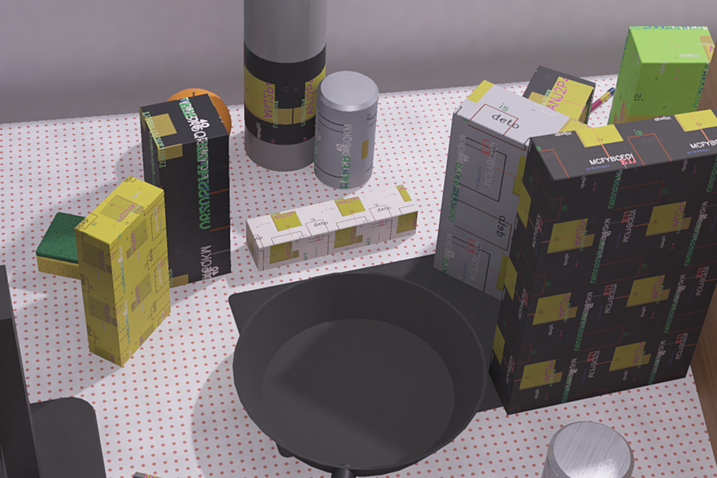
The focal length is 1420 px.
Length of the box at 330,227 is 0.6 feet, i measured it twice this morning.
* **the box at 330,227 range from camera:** 4.9 feet
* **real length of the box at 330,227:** 0.6 feet
